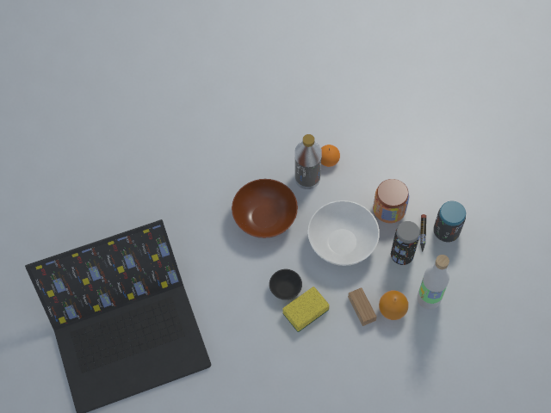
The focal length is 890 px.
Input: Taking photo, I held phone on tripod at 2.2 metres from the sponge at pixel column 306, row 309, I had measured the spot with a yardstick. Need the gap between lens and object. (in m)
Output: Depth: 2.2 metres.
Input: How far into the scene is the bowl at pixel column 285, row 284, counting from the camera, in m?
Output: The camera is 2.26 metres from the bowl at pixel column 285, row 284.
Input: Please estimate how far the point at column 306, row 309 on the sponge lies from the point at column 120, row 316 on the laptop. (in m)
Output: I get 0.46 metres.
